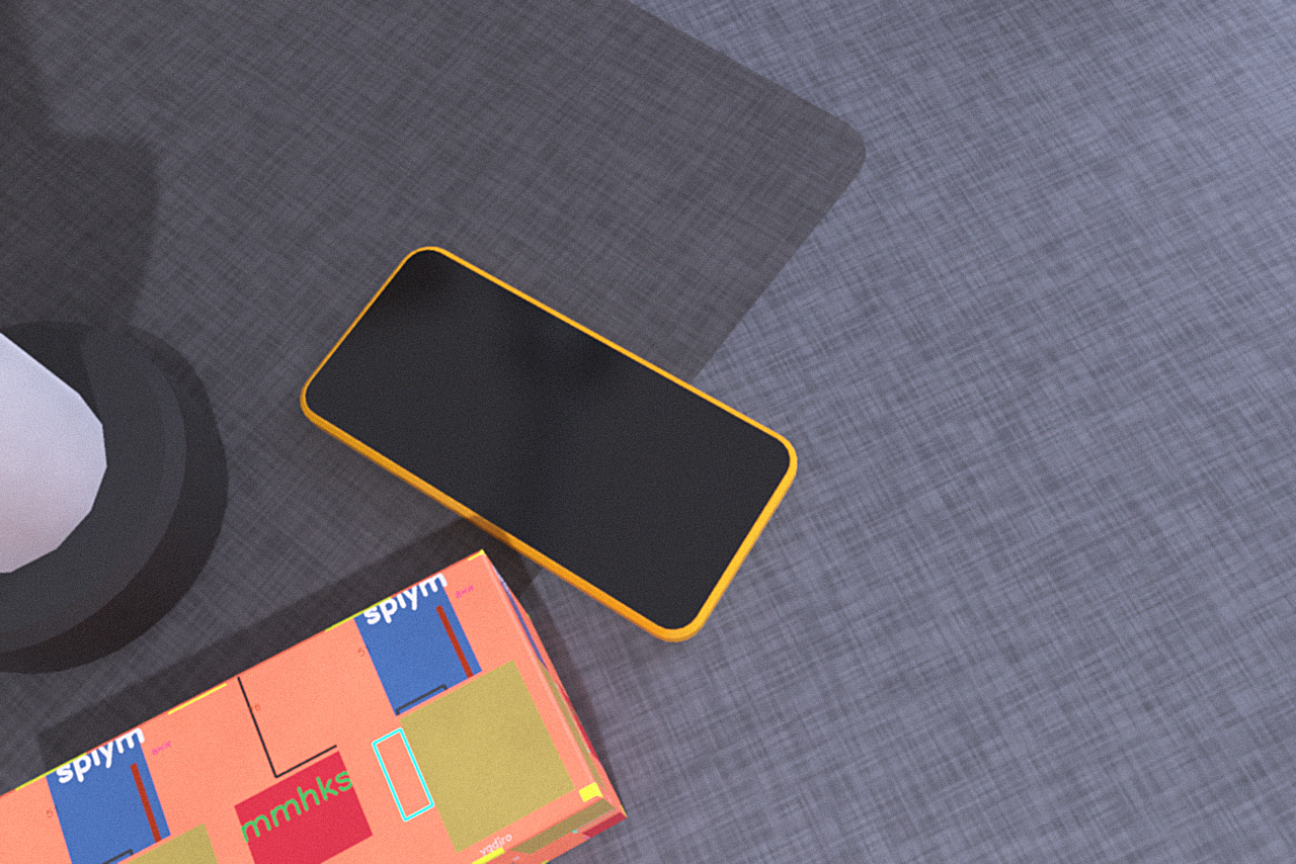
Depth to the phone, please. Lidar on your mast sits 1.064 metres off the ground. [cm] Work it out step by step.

Real size: about 6.8 cm
Endpoints: (487, 532), (606, 339)
Apparent size = sqrt((606 - 487)^2 + (532 - 339)^2) = 227 px
Focal length: about 1160 px
Distance = focal length * real size / apparent size = 1160 * 6.8 / 227 = 34.7 cm
